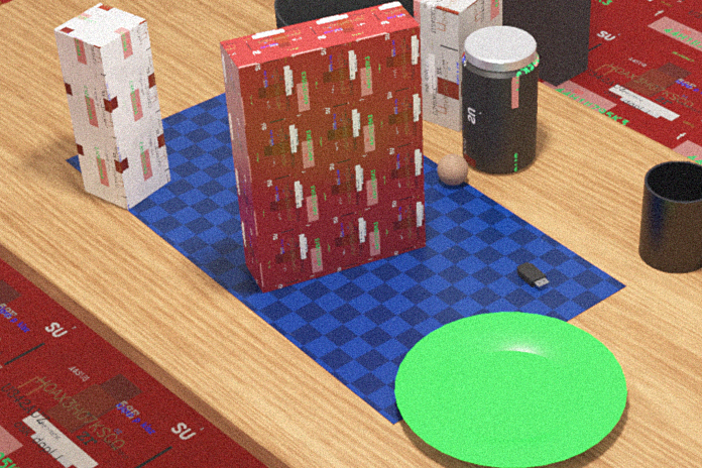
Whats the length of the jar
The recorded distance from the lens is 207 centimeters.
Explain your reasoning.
Distance from the camera = 207.0 cm (from the question)
Endpoints: (500, 26), (500, 173)
Apparent span = 173 - 26 = 147 px
Focal length ≈ 1580 px
Real span = distance from the camera · apparent span / focal length = 207.0 · 147 / 1580 = 19.3 cm
